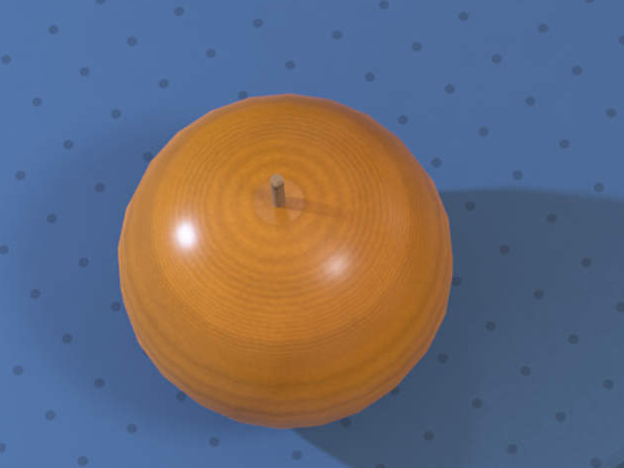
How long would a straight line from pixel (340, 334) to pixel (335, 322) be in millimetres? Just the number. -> 3
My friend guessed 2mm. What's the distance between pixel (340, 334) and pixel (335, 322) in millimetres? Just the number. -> 3
